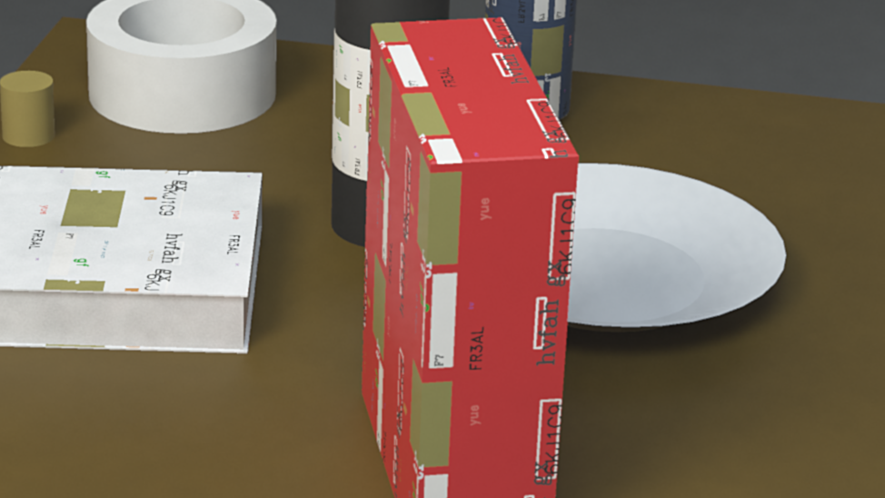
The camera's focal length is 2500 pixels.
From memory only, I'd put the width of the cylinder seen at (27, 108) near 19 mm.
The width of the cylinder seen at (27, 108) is 30 mm.
